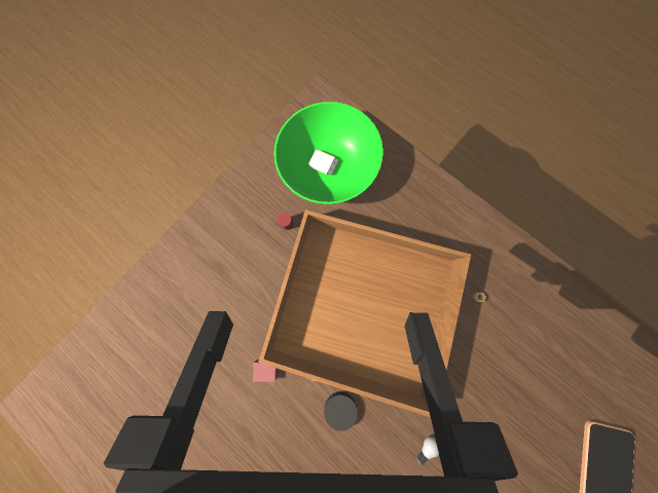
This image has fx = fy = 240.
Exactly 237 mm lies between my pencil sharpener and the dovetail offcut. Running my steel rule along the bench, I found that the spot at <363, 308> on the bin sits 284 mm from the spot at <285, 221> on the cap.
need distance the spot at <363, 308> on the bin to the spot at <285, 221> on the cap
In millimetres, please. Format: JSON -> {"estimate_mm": 284}
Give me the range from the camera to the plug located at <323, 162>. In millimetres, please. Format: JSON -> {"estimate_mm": 617}
